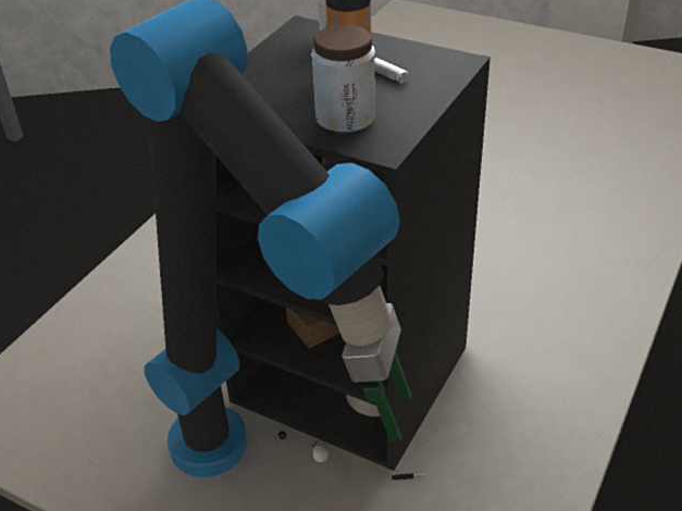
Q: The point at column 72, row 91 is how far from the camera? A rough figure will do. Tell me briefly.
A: Roughly 405 cm from the viewpoint.
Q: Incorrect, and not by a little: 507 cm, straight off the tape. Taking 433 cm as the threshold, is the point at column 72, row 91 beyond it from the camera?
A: yes
